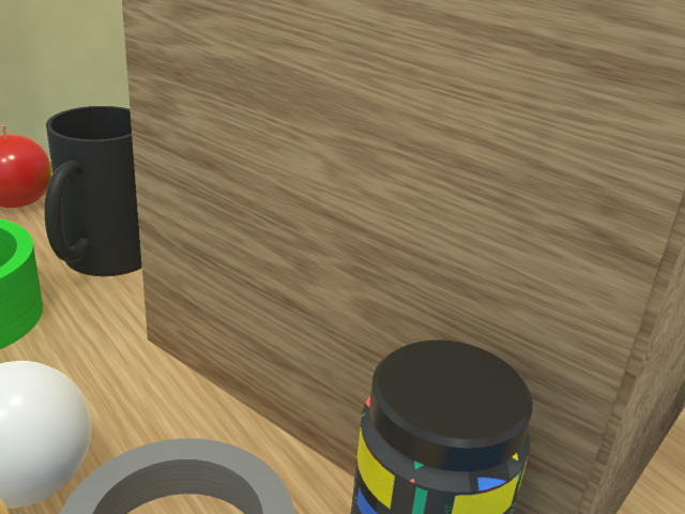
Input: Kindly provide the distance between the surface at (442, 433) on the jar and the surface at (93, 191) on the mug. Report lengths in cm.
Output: 33.9
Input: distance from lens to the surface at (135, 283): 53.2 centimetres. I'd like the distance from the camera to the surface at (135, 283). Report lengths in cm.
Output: 53.2
